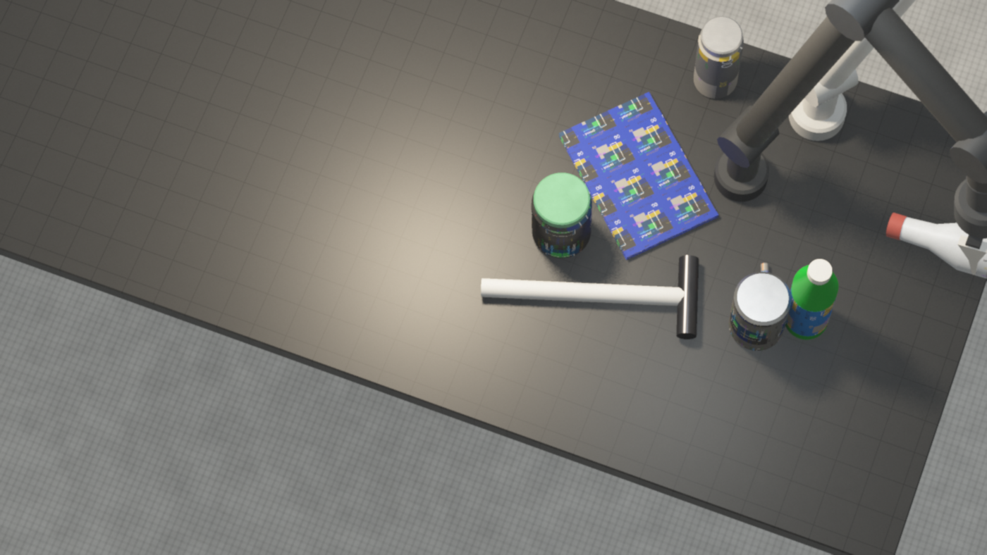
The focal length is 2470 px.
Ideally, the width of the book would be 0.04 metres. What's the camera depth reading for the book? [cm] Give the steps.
Actual size ≈ 13.9 cm
Opposite edges: (594, 199), (681, 151)
Size in pixels = sqrt((681 - 594)^2 + (199 - 151)^2) = 99 px
Distance = focal length * actual size / size in pixels = 2470 * 13.9 / 99 = 346.8 cm
